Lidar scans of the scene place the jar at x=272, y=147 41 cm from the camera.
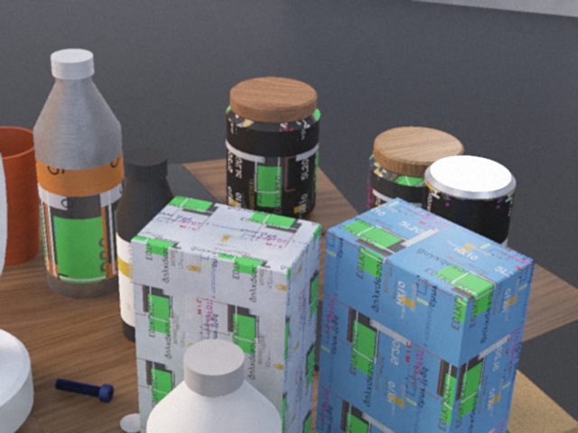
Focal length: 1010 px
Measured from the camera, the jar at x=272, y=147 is 41 cm away.
